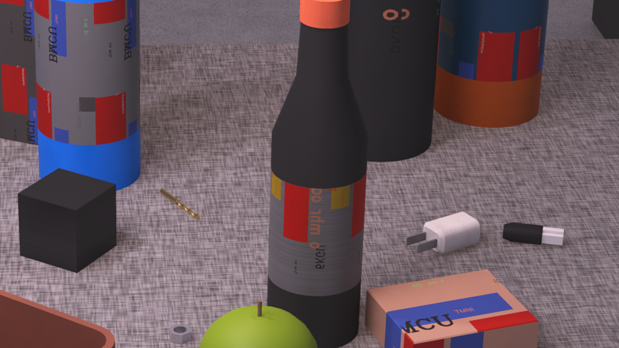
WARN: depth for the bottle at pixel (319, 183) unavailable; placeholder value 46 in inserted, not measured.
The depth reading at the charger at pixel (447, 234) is 52.8 in.
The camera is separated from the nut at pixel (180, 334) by 48.3 in.
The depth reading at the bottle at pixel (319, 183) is 46.3 in.
